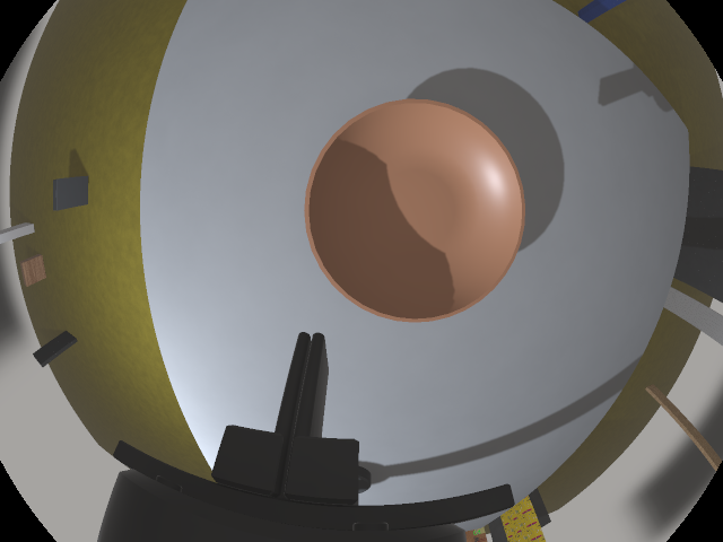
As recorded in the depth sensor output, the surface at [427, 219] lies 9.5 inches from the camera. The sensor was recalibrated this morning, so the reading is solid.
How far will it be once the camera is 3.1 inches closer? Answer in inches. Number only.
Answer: 6.4
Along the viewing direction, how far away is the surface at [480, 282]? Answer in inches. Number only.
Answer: 9
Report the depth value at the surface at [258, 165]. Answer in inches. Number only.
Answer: 9.2
